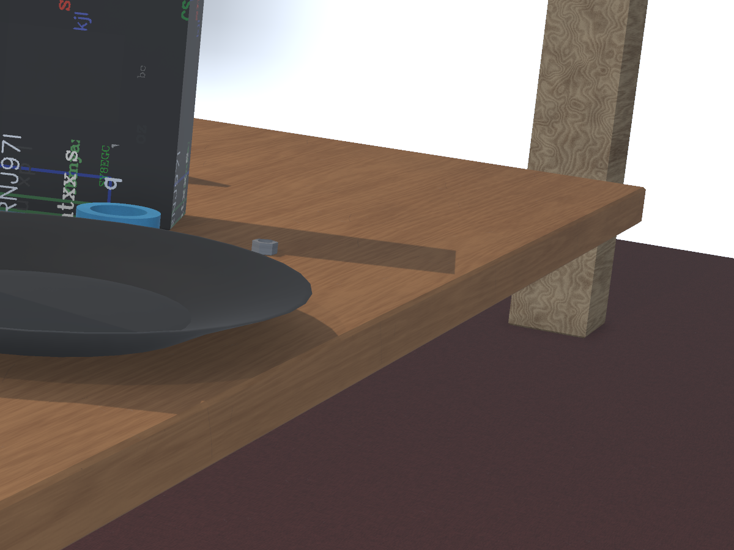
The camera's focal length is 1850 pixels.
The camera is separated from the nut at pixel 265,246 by 105.3 cm.
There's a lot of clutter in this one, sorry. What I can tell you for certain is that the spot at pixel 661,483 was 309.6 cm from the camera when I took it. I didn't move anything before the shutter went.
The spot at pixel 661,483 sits 309.6 cm from the camera.
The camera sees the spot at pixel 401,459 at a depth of 307.3 cm.
